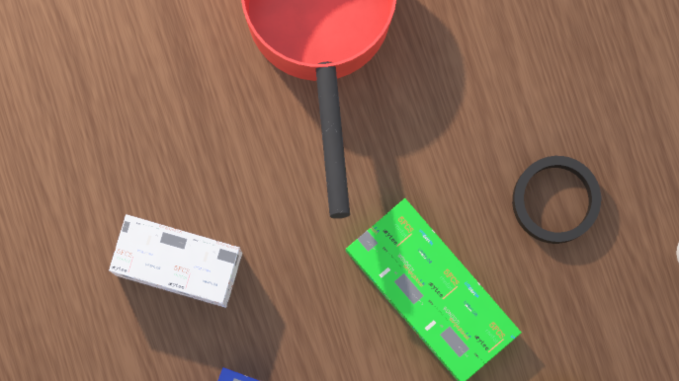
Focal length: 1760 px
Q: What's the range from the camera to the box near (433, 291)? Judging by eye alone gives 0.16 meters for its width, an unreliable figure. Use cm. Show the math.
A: Physical size ≈ 8.9 cm
Edges: (402, 317), (463, 265)
Size in pixels = sqrt((463 - 402)^2 + (317 - 265)^2) = 80 px
Depth = focal length * physical size / size in pixels = 1760 * 8.9 / 80 = 195.8 cm
